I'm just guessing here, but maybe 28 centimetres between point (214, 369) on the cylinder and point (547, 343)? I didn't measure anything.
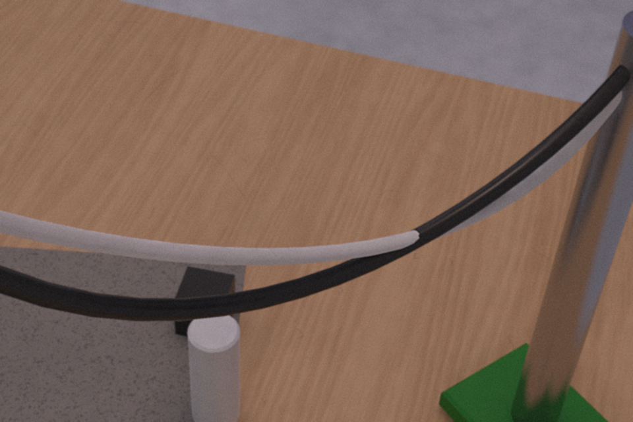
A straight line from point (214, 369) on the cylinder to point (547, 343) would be 17 centimetres long.
